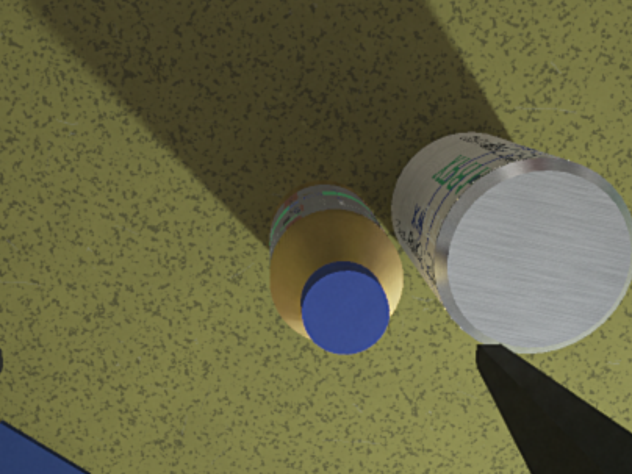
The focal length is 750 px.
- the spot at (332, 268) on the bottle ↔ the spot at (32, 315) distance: 200 mm.
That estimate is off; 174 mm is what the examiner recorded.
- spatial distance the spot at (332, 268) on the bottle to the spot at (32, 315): 174 mm.
